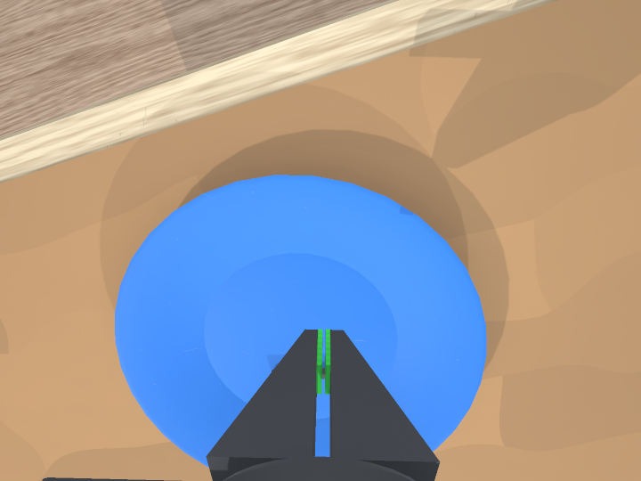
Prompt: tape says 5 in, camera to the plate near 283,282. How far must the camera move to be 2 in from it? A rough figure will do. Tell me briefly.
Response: Going by the figure you gave, it's 3 in.

